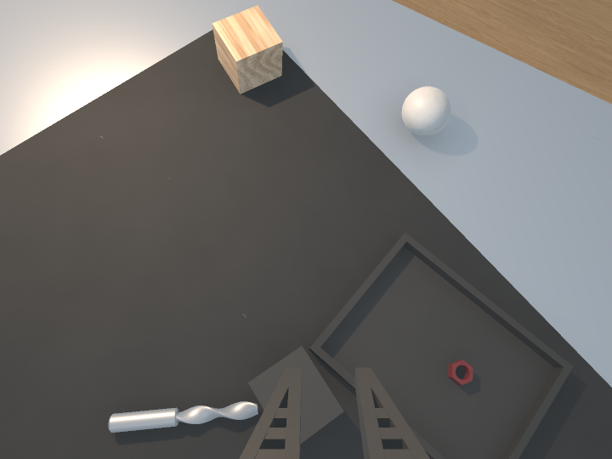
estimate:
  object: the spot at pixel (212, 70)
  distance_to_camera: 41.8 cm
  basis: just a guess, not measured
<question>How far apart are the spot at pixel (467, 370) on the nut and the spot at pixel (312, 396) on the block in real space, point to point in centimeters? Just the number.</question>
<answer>13.3</answer>
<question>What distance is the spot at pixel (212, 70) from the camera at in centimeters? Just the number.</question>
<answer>41.1</answer>
